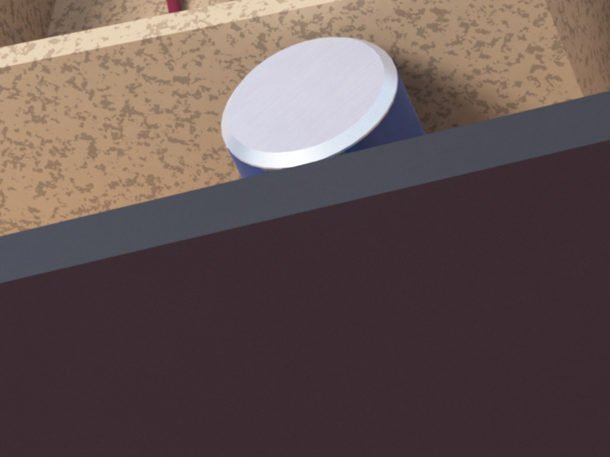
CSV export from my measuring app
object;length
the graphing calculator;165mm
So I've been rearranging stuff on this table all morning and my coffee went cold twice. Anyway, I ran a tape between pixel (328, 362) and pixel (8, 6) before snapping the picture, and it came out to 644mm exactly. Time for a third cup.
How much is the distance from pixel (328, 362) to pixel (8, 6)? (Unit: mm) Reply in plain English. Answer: Between pixel (328, 362) and pixel (8, 6), the distance is 644mm.
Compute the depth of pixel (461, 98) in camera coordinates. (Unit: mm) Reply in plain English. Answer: The depth of pixel (461, 98) is 1428mm.
